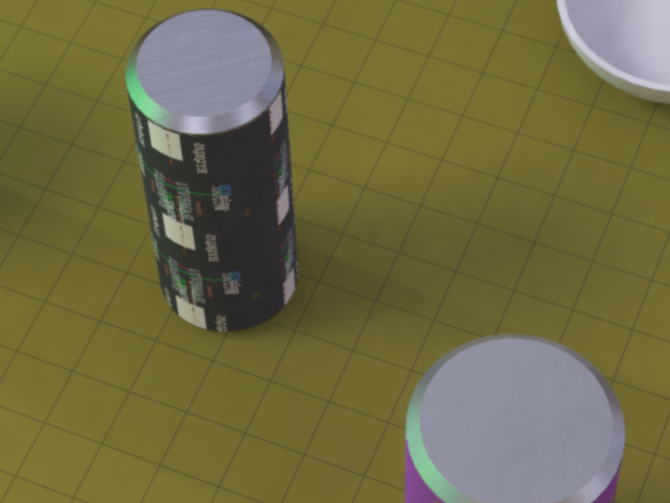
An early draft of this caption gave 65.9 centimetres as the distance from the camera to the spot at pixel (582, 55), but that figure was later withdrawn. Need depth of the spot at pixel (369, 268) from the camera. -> approx. 81.2 centimetres
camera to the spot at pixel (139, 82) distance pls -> approx. 69.4 centimetres
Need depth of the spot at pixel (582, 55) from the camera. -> approx. 83.1 centimetres
